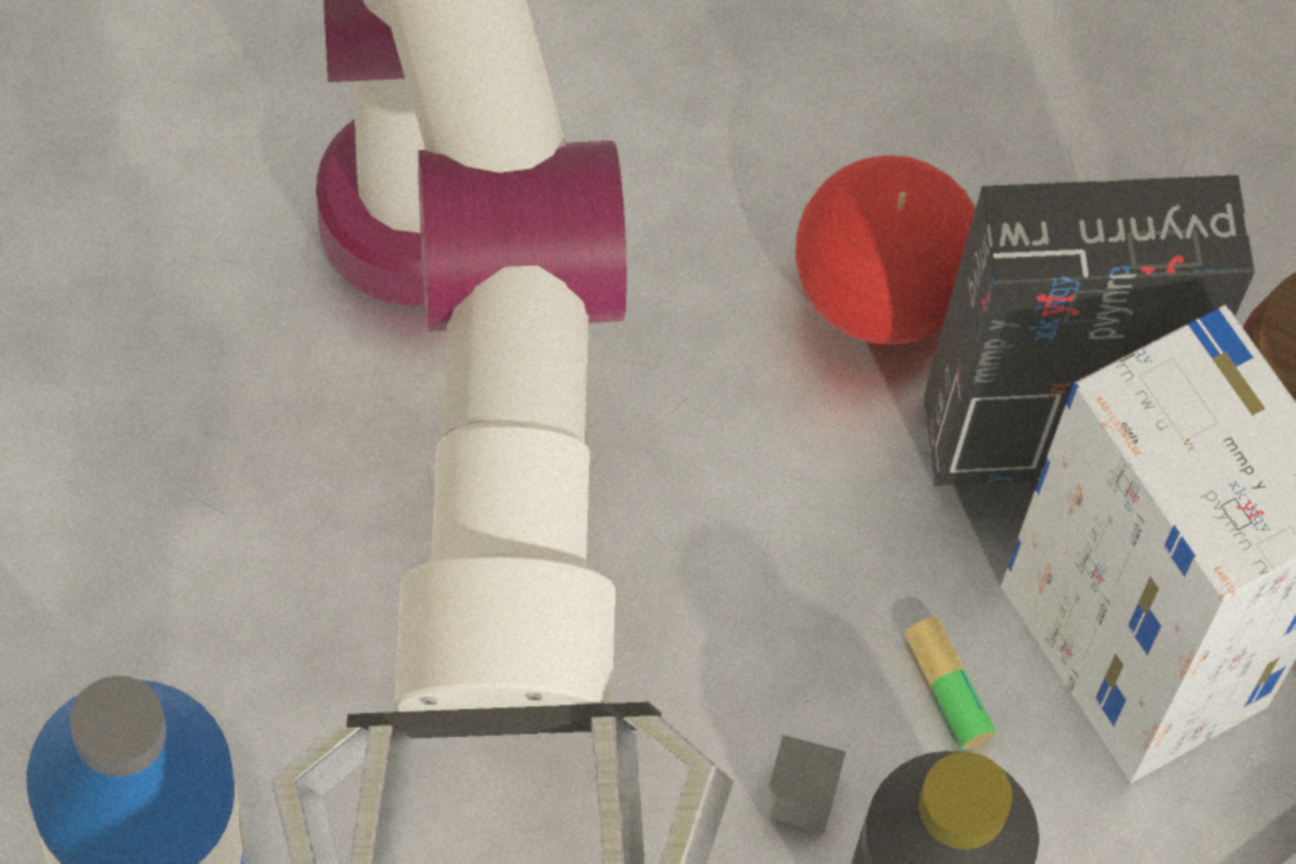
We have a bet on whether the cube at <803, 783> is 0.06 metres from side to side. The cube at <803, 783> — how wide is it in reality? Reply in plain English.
The span of the cube at <803, 783> from edge to edge is 0.02 metres.
